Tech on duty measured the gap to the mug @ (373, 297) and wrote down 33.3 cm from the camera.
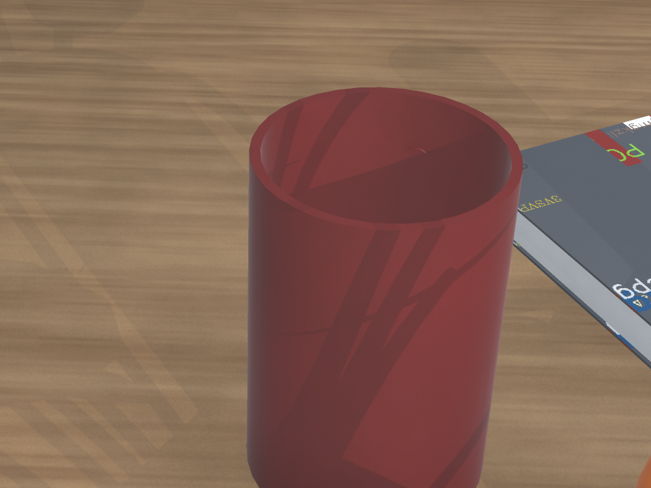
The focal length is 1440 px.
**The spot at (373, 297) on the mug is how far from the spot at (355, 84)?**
around 25.8 cm

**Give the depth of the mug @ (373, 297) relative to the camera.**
33.3 cm

